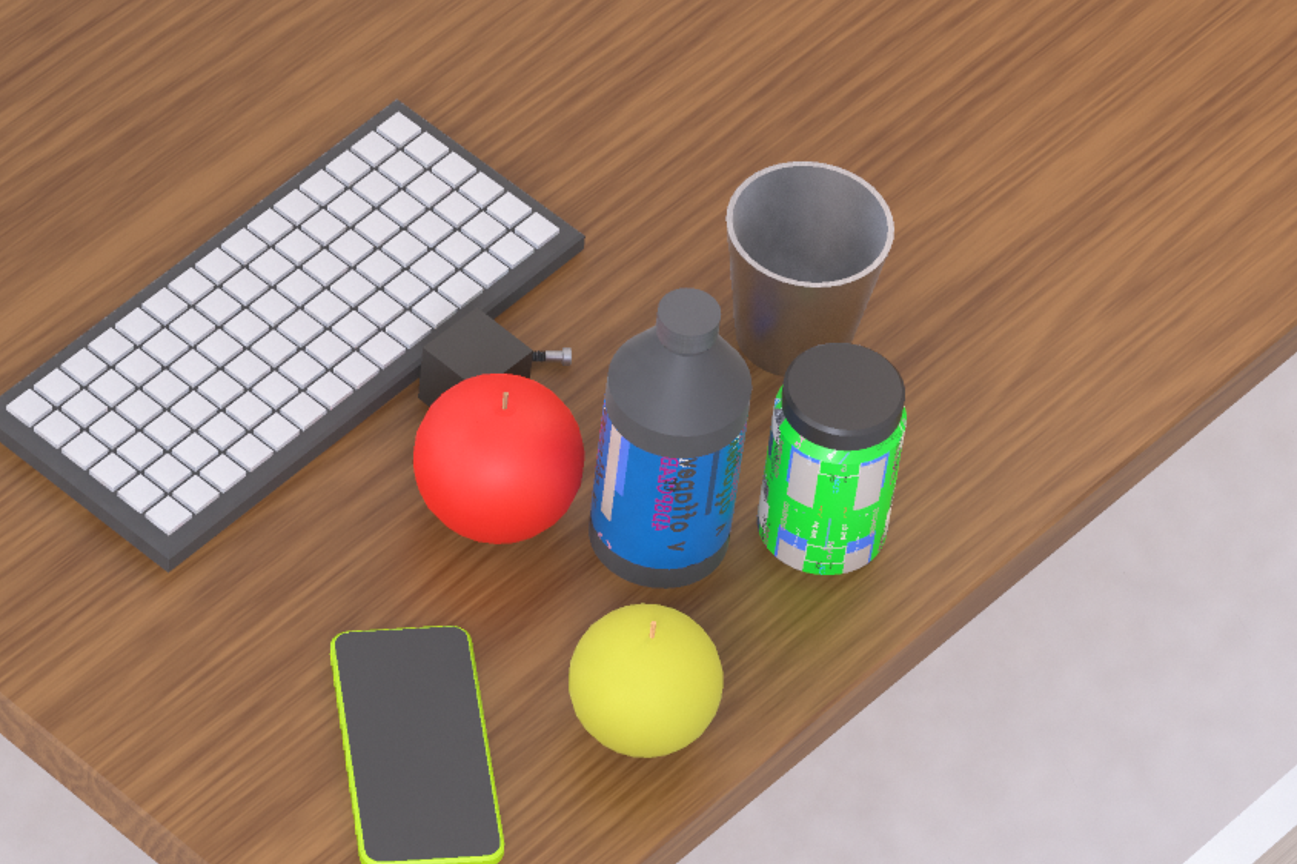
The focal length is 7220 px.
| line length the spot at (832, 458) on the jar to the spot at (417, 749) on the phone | 0.24 m. |
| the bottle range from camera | 3.43 m. |
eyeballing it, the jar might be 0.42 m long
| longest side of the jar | 0.12 m. |
